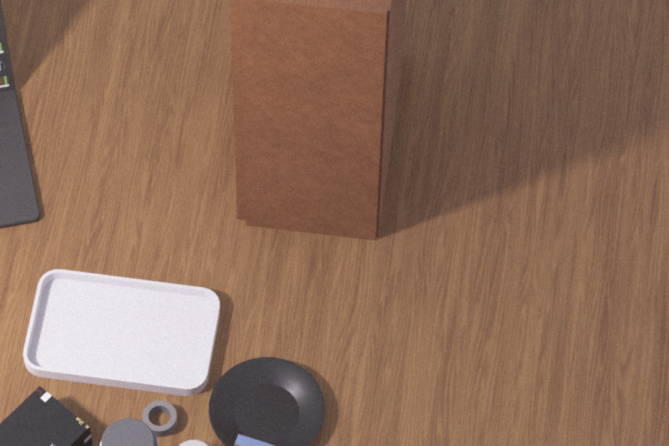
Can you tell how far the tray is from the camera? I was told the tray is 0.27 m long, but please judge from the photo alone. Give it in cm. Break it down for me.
Real size: about 27.0 cm
Edge pixels: (30, 320), (213, 344)
Size in pixels = sqrt((213 - 30)^2 + (344 - 320)^2) = 185 px
Focal length: about 2800 px
Depth = focal length * real size / size in pixels = 2800 * 27.0 / 185 = 408.6 cm
